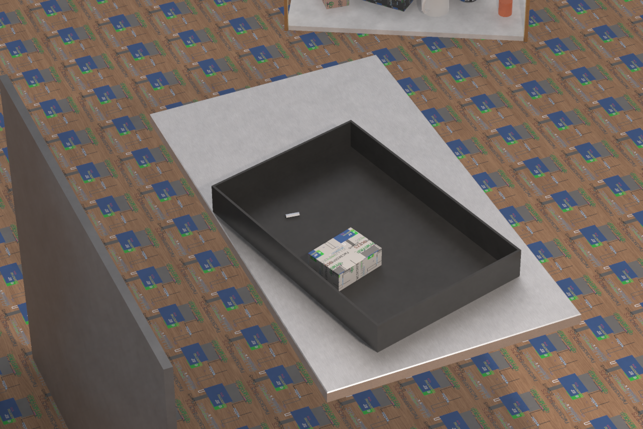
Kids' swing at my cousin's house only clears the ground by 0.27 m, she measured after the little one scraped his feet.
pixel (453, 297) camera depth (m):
4.91
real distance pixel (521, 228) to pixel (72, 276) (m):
1.57
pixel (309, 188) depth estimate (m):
5.27
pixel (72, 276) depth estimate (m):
5.08
